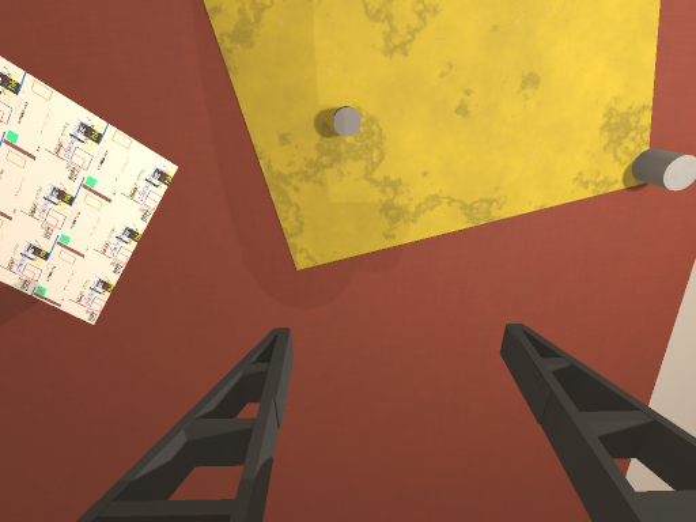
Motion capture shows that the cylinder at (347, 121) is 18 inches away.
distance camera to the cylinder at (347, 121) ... 18 inches
